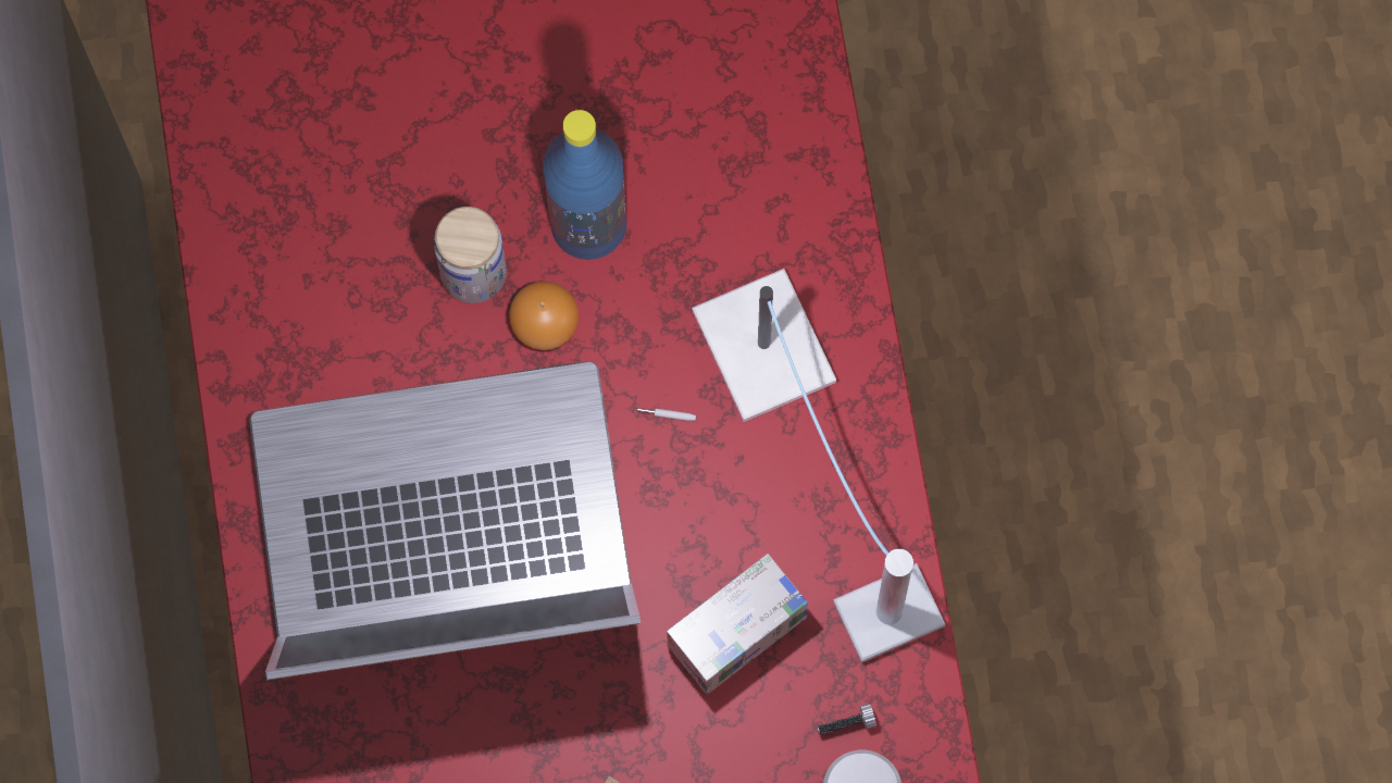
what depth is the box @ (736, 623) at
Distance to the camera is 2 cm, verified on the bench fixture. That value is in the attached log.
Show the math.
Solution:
2 cm can't be right, so I'll go by the picture.
Physical size ≈ 7.0 cm
Edges: (715, 595), (759, 652)
Size in pixels = sqrt((759 - 715)^2 + (652 - 595)^2) = 72 px
Focal length ≈ 4070 px
Distance = focal length * physical size / size in pixels = 4070 * 7.0 / 72 = 395.7 cm
